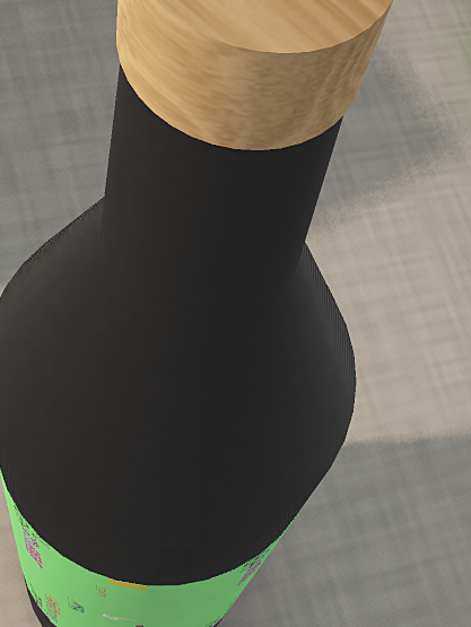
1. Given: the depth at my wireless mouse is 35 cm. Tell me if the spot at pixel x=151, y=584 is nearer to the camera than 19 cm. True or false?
False
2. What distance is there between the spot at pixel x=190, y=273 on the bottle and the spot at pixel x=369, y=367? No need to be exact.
29 cm
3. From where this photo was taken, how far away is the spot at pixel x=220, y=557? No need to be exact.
21 cm
